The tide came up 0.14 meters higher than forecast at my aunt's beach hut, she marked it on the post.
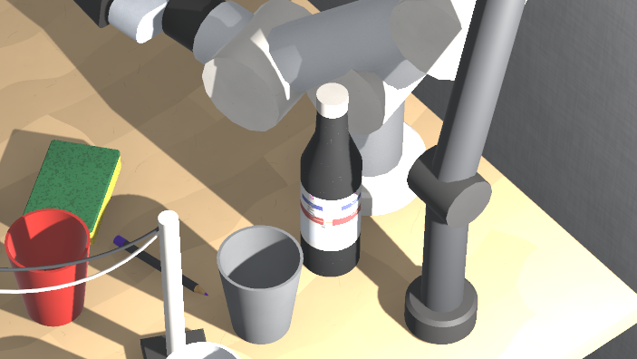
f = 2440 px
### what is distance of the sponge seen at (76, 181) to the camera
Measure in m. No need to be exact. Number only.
2.5

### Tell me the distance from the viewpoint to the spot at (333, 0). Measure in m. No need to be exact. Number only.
2.8

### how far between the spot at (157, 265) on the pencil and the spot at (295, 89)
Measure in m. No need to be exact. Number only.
0.2

